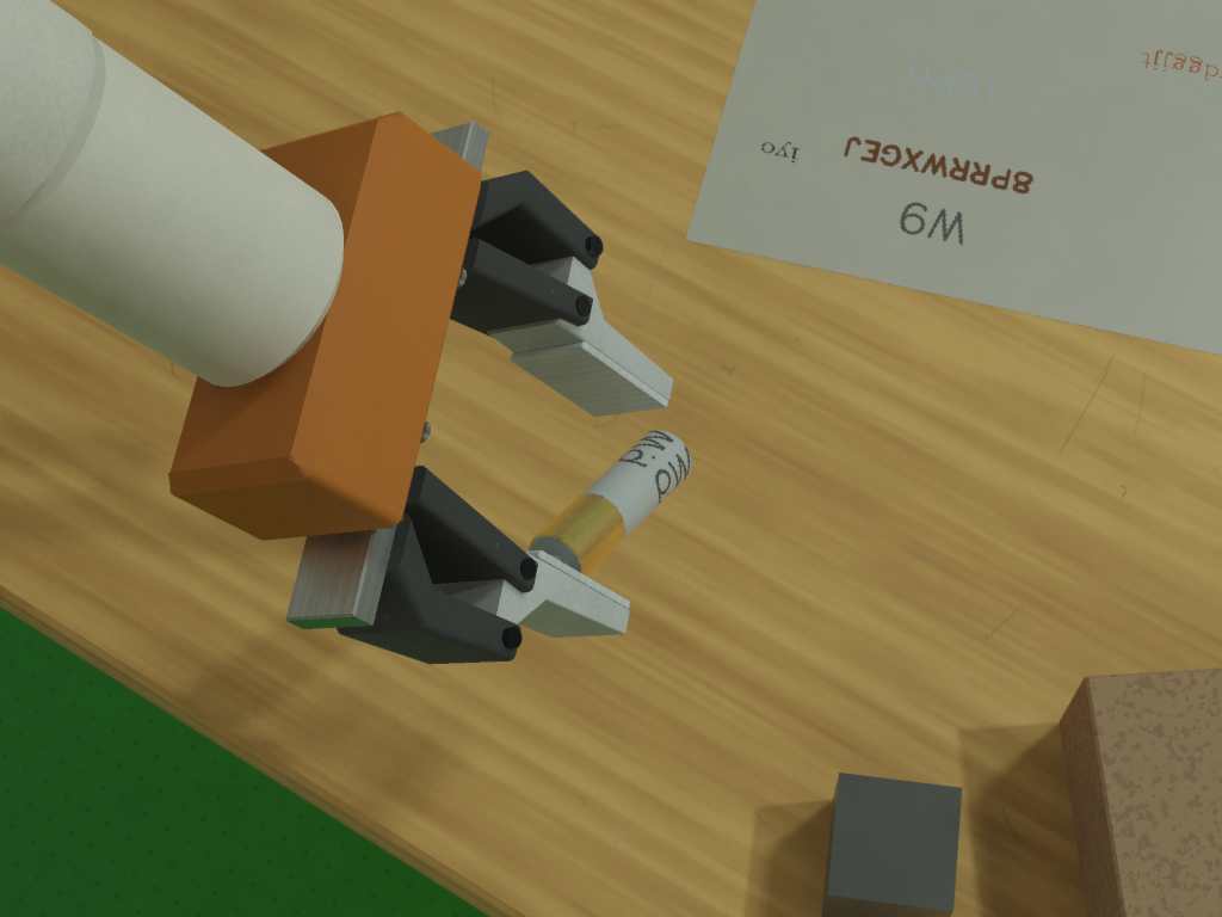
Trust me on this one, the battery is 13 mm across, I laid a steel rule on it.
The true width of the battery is 13 mm.
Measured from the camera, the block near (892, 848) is 470 mm away.
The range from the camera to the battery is 426 mm.
